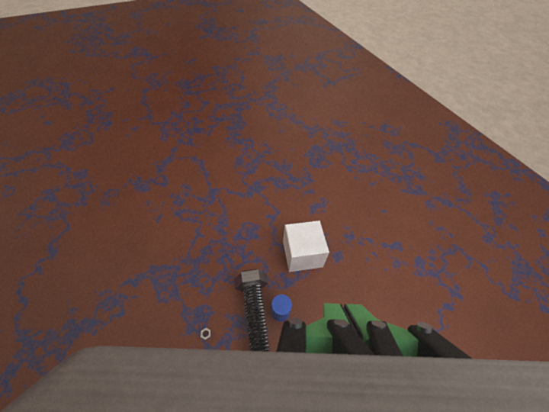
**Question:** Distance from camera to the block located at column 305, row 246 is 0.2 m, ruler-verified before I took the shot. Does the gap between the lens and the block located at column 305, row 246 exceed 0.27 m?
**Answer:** No.

